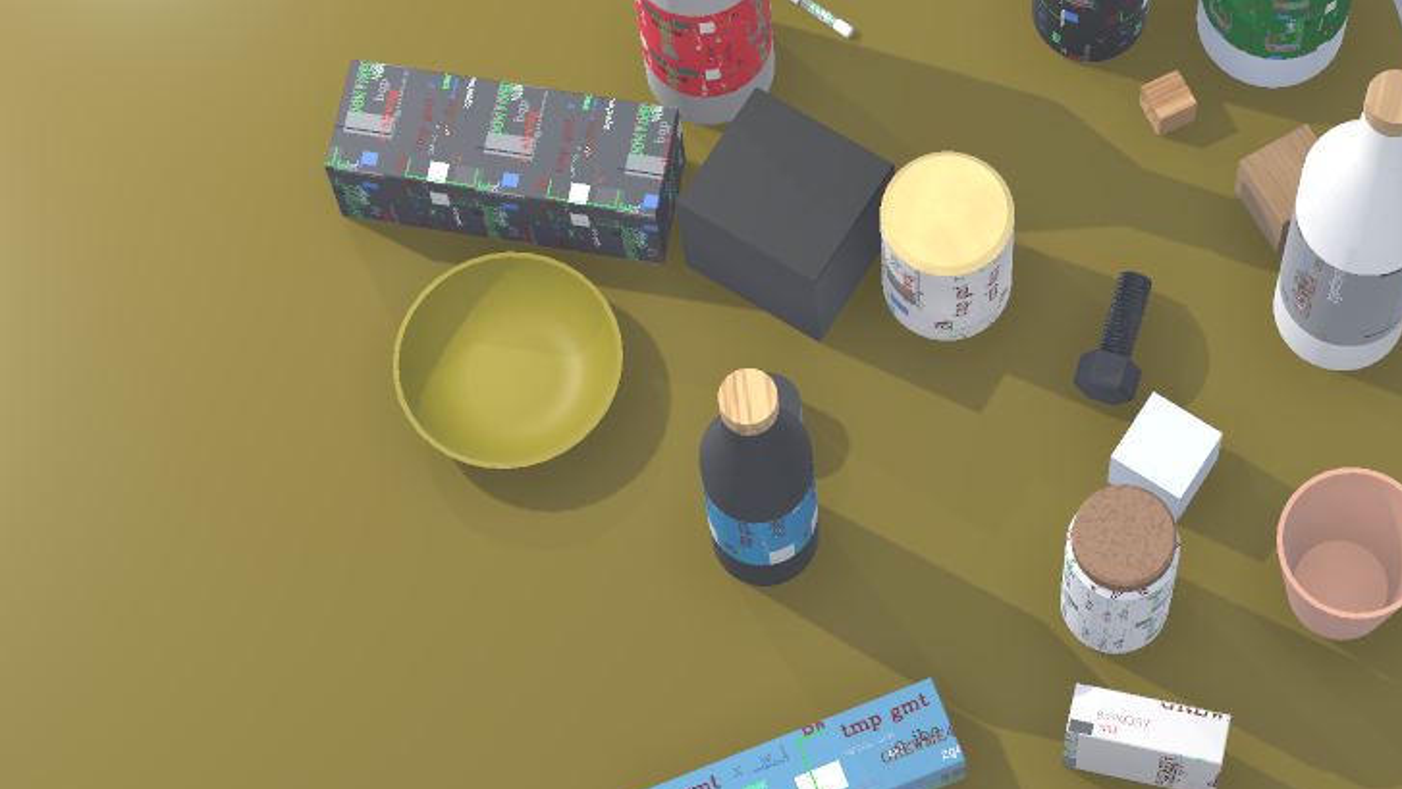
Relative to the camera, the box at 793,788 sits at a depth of 2.06 meters.
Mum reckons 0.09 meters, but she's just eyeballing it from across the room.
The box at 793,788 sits 2.06 meters from the camera.
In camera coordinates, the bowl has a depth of 2.2 meters.
